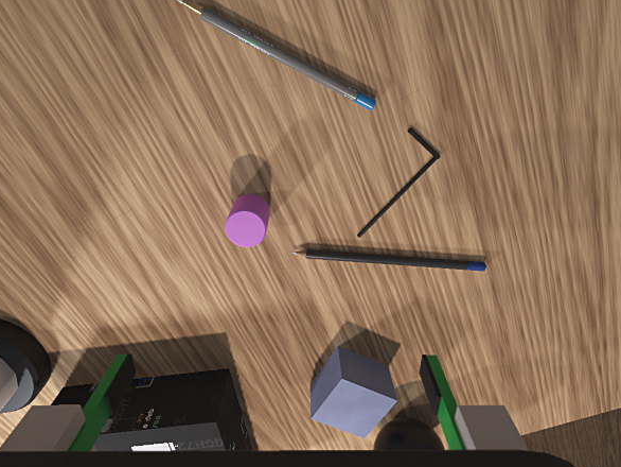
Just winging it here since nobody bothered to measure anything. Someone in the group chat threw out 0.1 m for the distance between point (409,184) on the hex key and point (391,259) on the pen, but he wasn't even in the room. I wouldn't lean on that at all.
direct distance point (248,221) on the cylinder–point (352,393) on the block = 0.16 m
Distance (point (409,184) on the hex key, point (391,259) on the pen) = 0.06 m
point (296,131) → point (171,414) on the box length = 0.23 m
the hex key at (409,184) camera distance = 0.27 m
